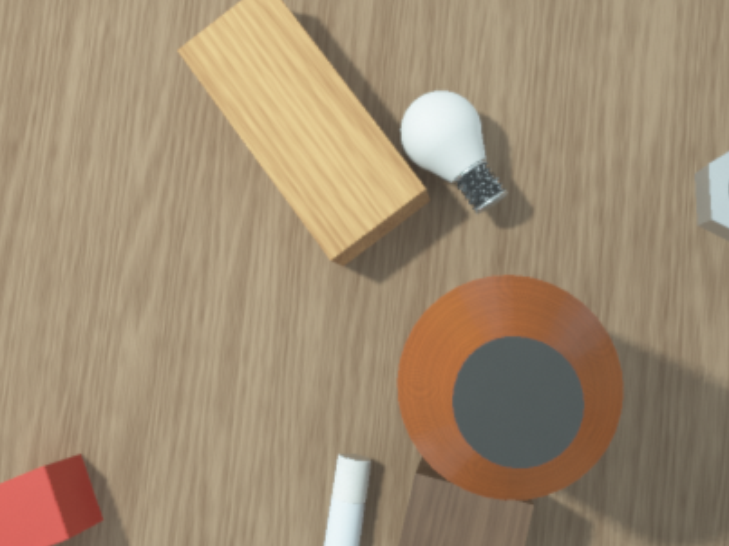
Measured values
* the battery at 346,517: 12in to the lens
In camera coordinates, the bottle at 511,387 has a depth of 6.7in.
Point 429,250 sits 12.6in from the camera.
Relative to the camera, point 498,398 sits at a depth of 6.7in.
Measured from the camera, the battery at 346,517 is 12in away.
